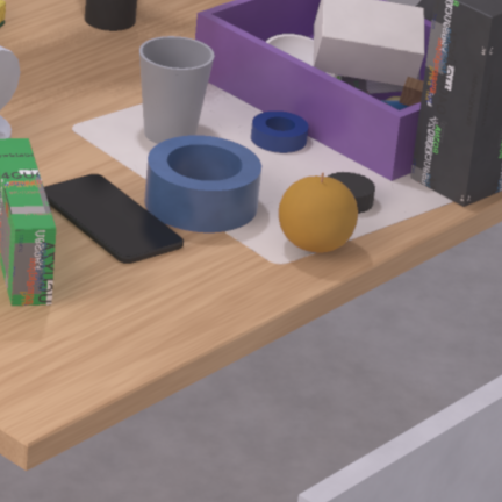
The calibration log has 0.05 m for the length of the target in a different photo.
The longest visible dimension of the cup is 0.11 m.
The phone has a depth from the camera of 2.53 m.
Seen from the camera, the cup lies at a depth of 2.64 m.
